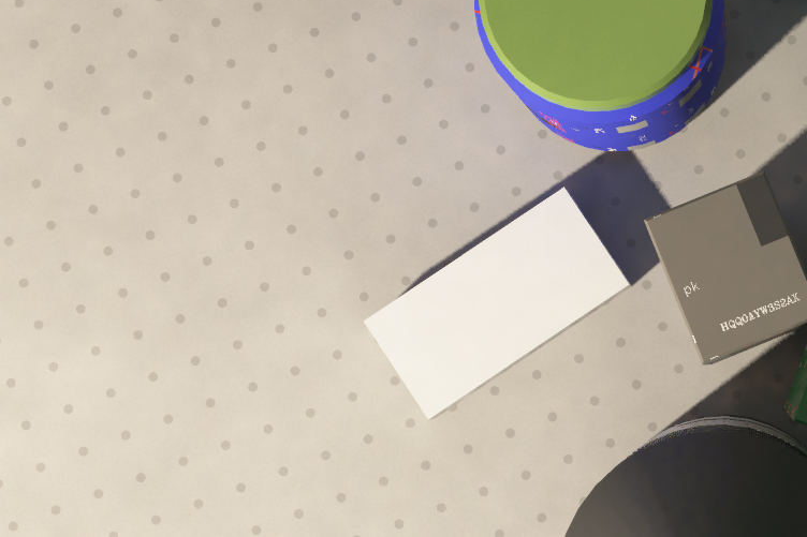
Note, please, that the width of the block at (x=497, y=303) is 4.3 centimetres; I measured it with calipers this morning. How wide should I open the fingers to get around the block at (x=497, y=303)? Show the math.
True size = 4.3 cm (your figure)
Answer: 4.3 cm
